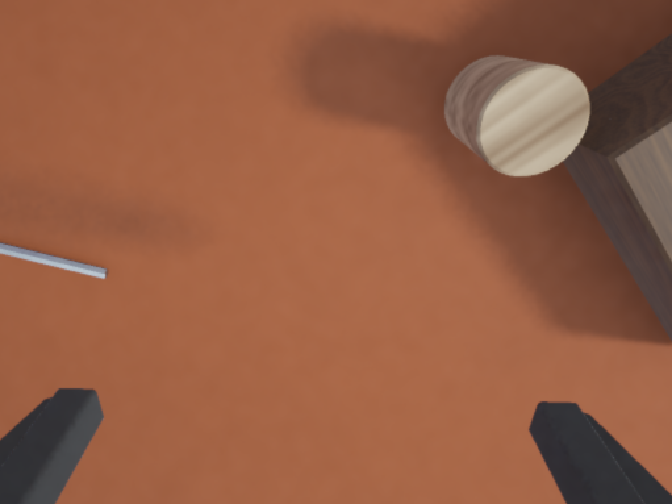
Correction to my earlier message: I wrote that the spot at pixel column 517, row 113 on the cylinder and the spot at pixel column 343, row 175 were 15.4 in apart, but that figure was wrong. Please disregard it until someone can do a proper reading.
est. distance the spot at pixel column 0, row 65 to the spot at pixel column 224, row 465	6.3 in
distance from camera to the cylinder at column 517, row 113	3.5 in
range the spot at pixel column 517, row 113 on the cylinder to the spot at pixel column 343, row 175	1.9 in
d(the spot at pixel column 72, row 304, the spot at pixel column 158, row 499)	4.2 in
